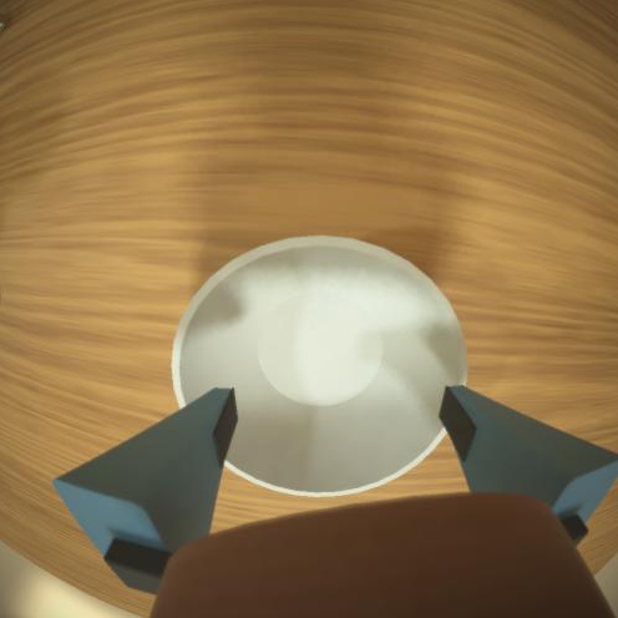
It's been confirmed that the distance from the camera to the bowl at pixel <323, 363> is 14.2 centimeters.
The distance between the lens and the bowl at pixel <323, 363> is 14.2 centimeters.
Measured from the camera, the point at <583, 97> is 9.9 centimeters away.
